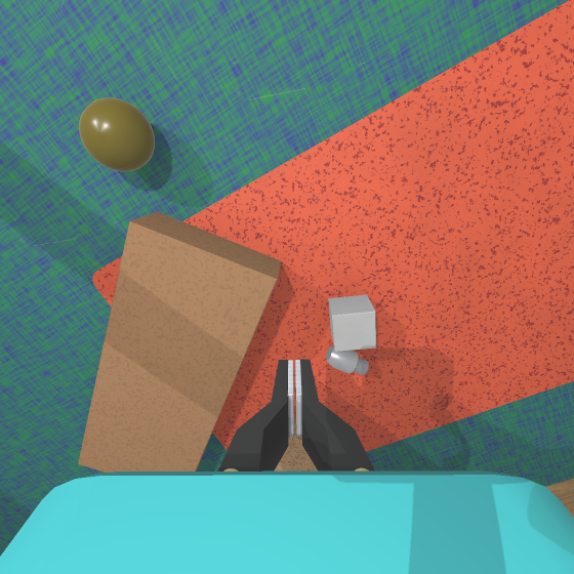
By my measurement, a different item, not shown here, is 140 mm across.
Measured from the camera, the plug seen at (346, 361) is 260 mm away.
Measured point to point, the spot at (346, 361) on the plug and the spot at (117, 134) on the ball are 228 mm apart.
